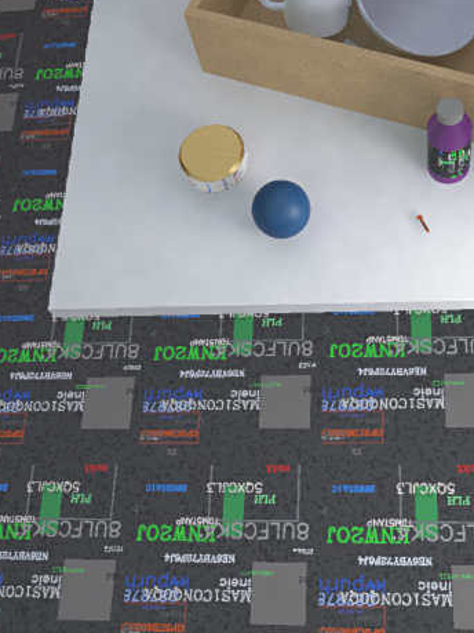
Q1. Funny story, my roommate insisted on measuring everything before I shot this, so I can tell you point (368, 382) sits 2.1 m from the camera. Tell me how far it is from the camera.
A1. 2.1 m.

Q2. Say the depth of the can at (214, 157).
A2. 1.27 m.

